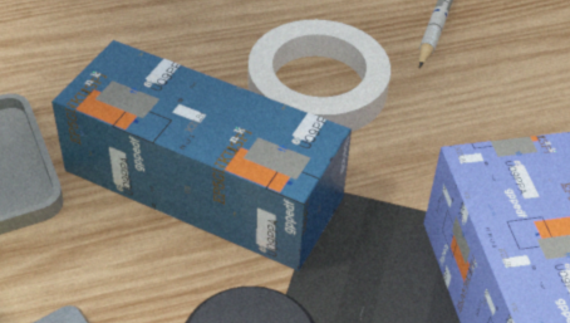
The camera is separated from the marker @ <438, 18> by 810 mm.
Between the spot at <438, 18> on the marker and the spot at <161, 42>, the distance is 241 mm.
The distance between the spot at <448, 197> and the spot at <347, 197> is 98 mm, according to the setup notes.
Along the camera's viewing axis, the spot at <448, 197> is 607 mm out.
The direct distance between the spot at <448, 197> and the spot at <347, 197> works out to 98 mm.
